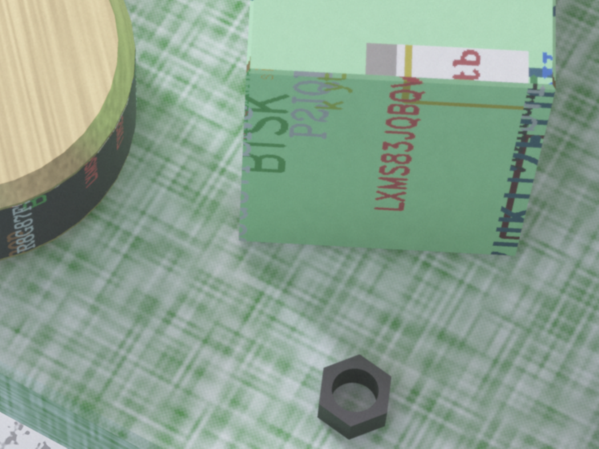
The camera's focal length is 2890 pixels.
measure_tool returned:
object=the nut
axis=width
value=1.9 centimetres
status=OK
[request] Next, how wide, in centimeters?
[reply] 1.9 centimetres
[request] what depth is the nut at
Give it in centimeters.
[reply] 81.1 centimetres
